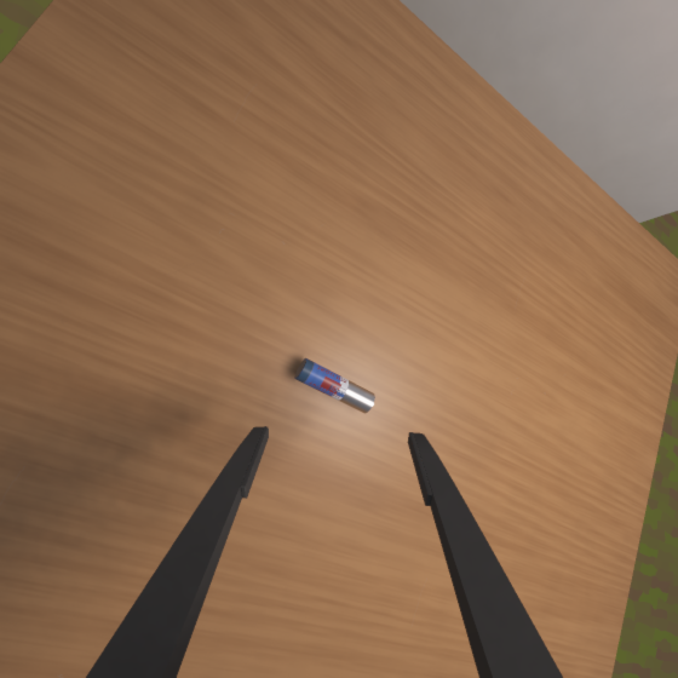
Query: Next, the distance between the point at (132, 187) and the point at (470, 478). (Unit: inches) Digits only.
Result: 14.6
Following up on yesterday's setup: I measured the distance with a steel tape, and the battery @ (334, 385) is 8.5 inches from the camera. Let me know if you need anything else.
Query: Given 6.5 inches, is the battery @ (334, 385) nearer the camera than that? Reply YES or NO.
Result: NO
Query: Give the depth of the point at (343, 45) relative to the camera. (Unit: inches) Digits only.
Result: 9.9
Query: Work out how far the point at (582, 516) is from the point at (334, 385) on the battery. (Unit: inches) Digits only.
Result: 12.7
